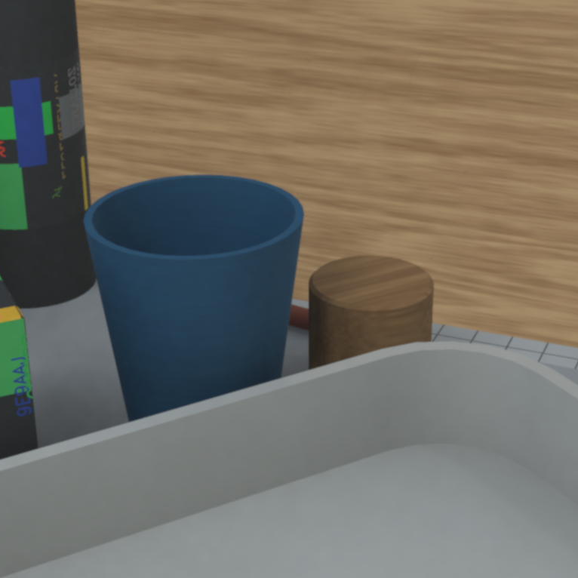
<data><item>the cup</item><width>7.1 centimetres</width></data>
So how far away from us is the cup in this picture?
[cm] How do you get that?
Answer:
Physical size ≈ 7.1 cm (your figure)
Edges: (103, 309), (296, 265)
Apparent size = √((296 - 103)² + (309 - 265)²) = 198 px
Focal length ≈ 1360 px
Depth = focal length · physical size / apparent size = 1360 · 7.1 / 198 = 48.8 cm
